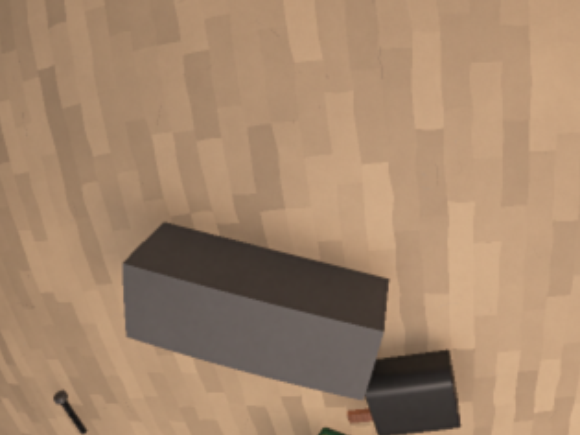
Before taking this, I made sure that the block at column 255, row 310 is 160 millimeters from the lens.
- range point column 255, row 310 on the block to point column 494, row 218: 88 millimeters
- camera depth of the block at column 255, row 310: 160 millimeters
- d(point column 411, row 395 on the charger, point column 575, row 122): 117 millimeters
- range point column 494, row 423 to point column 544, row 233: 98 millimeters
